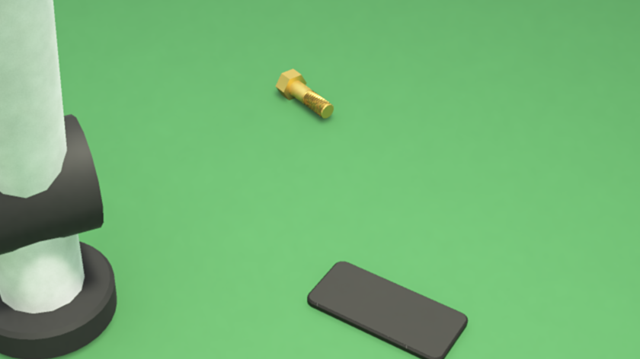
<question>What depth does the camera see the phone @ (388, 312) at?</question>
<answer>Its depth is about 93.7 centimeters.</answer>
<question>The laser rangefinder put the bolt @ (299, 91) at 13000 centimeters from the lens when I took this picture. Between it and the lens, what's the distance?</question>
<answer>Roughly 120 centimeters. The 13000 centimeters figure must have the wrong number or unit.</answer>
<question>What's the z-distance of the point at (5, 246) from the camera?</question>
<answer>Estimated at 80.6 centimeters.</answer>
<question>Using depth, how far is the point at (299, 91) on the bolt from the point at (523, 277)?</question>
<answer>My estimate is 36.8 centimeters.</answer>
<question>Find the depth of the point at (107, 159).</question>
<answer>About 111.7 centimeters.</answer>
